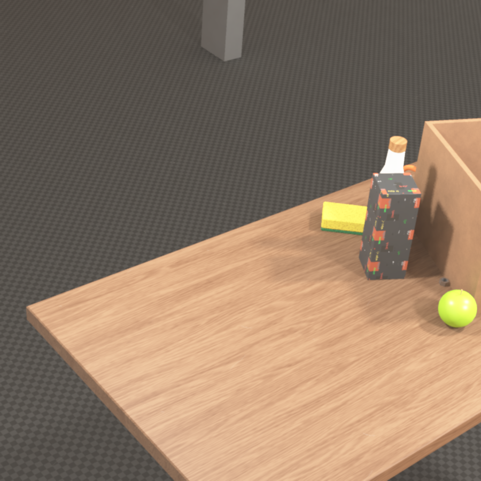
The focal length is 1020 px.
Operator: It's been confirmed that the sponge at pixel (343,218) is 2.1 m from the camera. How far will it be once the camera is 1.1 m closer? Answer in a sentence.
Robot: That comes to 1 m.
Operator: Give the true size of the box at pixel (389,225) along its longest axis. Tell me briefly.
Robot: 0.21 m.
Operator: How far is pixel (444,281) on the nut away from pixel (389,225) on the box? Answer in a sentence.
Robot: It comes to 0.17 m.
